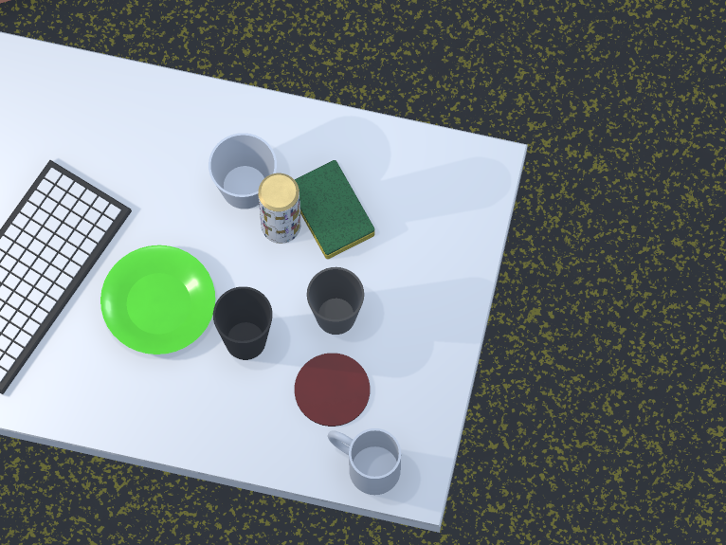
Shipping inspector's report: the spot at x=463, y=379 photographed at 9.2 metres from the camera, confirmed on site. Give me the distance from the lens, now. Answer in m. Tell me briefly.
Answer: From what you told me, 9.2 metres.
